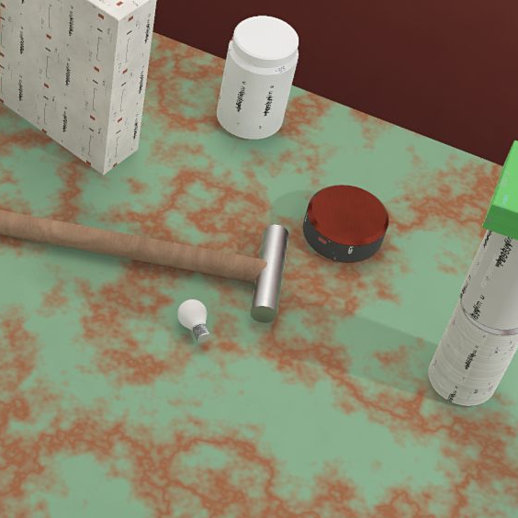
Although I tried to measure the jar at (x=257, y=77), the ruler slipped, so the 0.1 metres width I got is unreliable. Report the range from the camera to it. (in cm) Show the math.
True size ≈ 7.3 cm
Opposite edges: (224, 70), (290, 85)
Apparent size = sqrt((290 - 224)^2 + (85 - 70)^2) = 68 px
Focal length ≈ 1350 px
Distance from the camera = focal length * true size / apparent size = 1350 * 7.3 / 68 = 144.9 cm
